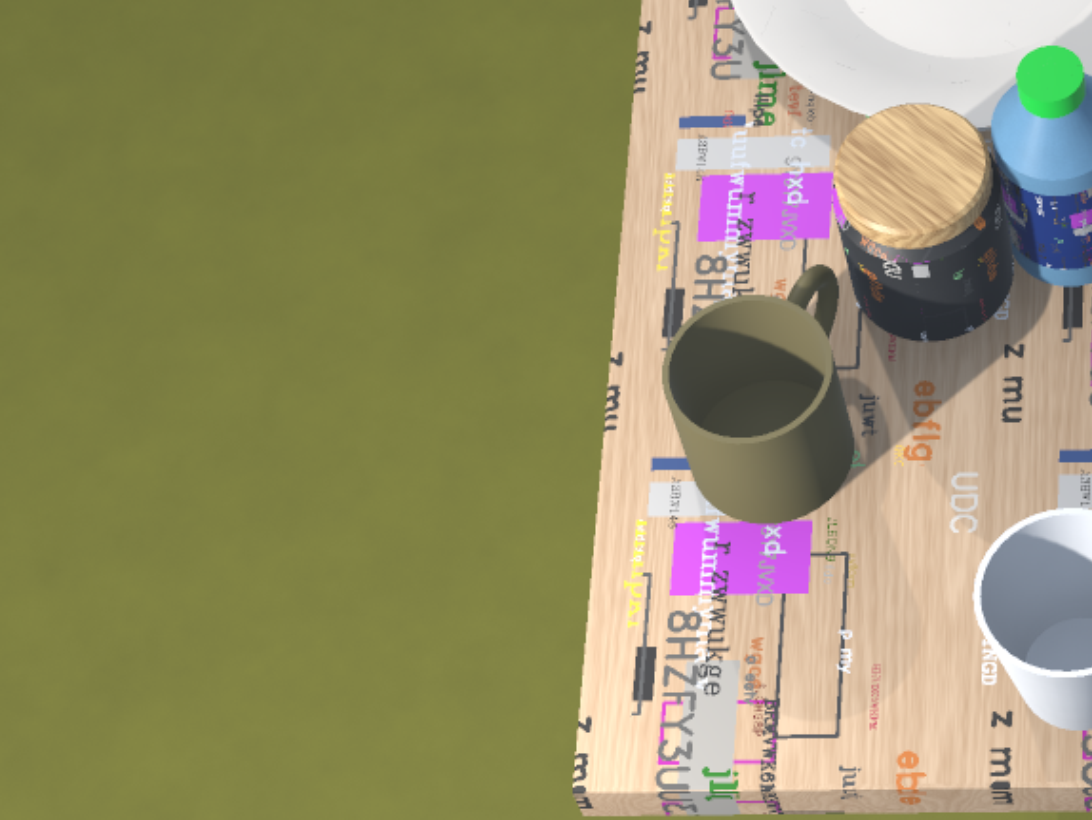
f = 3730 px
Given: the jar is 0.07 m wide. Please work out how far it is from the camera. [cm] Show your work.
Physical size = 7.0 cm, as given
Edges: (843, 241), (1002, 203)
Size in the image = sqrt((1002 - 843)**2 + (241 - 203)**2) = 163 px
Depth = focal length * physical size / size in the image = 3730 * 7.0 / 163 = 160.2 cm
